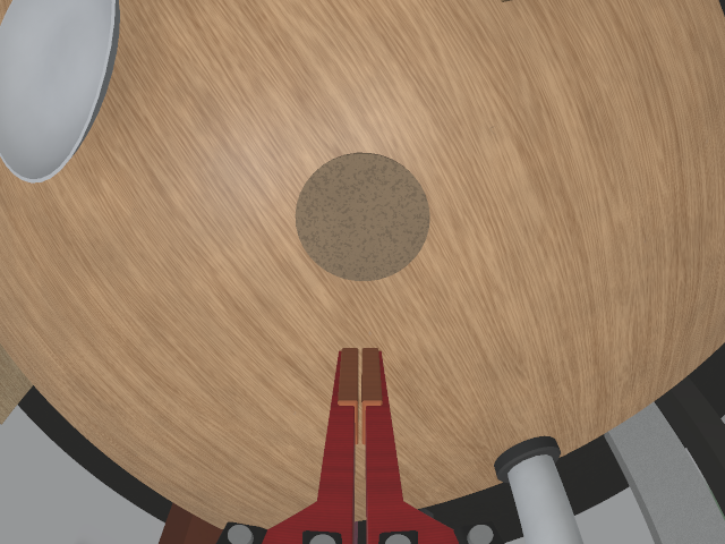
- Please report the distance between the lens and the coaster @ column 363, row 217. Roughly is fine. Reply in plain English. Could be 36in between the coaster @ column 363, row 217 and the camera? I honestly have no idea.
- I'd say 8in.
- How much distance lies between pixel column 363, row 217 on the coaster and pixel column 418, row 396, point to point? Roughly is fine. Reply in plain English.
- About 7in.
